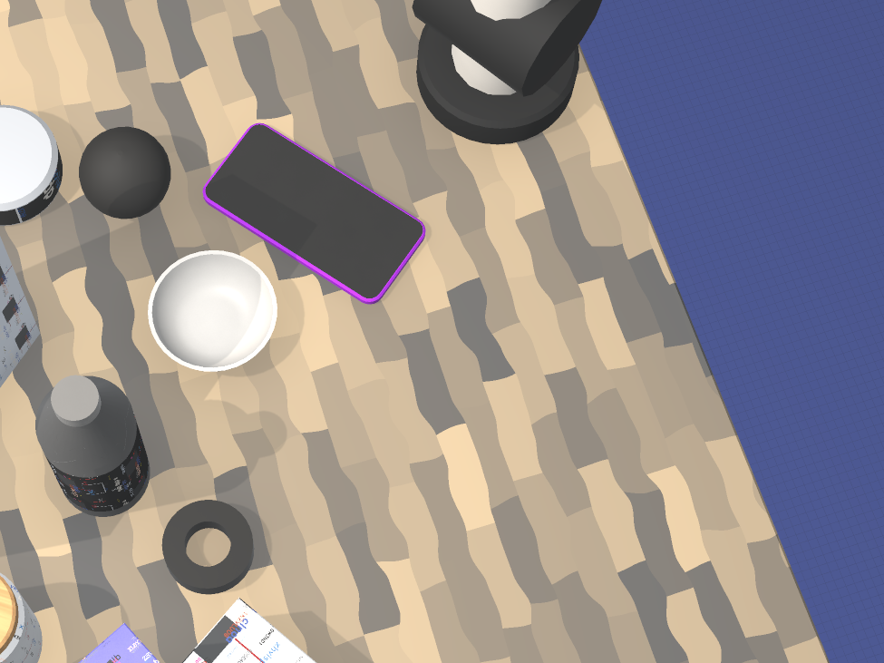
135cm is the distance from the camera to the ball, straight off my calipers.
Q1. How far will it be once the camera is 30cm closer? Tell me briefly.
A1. That would be 105cm.

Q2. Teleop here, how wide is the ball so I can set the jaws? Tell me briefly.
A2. 6cm

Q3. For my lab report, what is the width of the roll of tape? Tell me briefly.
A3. 6cm

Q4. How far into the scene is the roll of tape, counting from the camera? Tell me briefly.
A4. The depth is 132cm.

